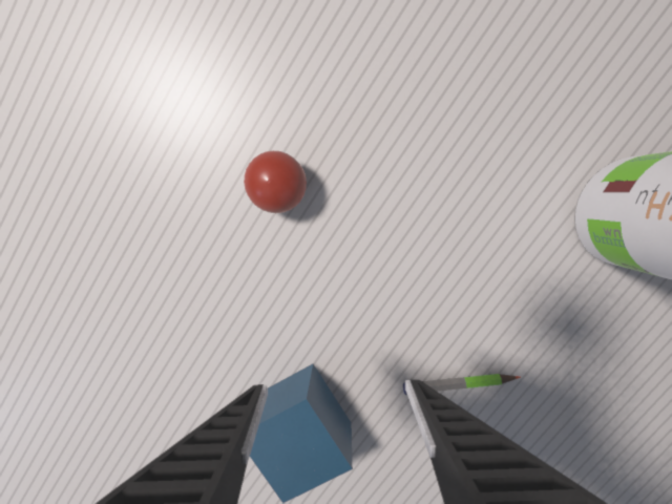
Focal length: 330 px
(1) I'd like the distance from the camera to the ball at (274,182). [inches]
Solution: 8
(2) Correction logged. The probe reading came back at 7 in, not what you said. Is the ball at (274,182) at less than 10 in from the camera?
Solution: Yes
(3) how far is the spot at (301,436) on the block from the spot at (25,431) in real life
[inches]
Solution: 9
